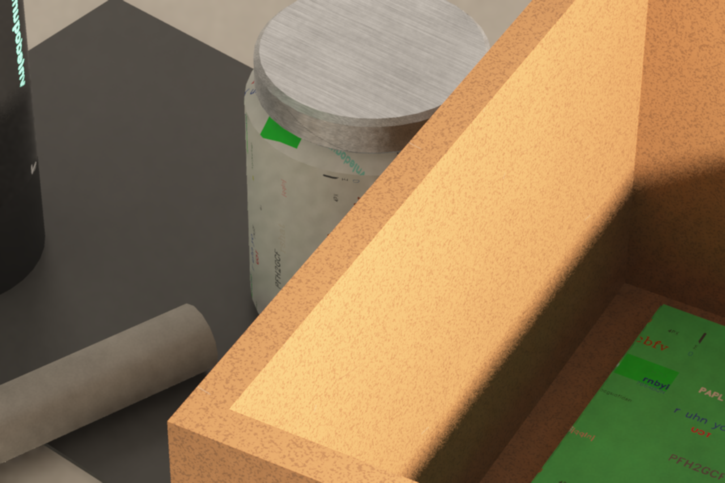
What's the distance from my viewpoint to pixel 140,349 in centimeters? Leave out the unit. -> 97.9
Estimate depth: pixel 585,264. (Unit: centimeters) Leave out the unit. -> 98.8
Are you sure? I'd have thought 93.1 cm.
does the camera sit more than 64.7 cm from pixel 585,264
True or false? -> true
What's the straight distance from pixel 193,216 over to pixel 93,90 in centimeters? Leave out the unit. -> 9.1
